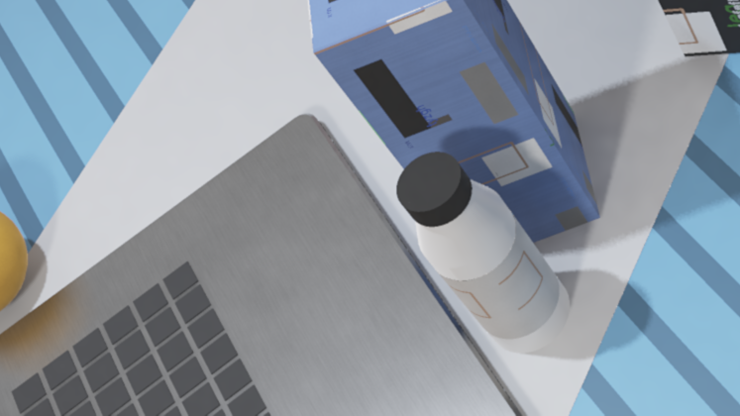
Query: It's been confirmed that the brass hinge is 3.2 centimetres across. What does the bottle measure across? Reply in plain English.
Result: Around 4.1 centimetres across.
